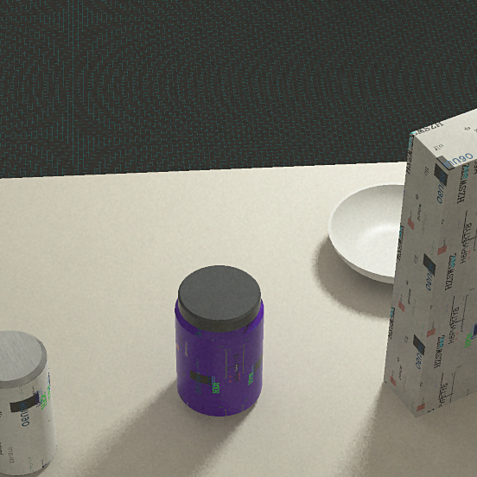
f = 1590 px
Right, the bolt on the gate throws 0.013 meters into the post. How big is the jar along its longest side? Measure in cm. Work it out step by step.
Depth ≈ 141.0 cm
Opposite edges: (219, 265), (219, 416)
Span in the image = 416 - 265 = 151 px
Actual span = depth × span in the image / focal length = 141.0 × 151 / 1590 = 13.4 cm
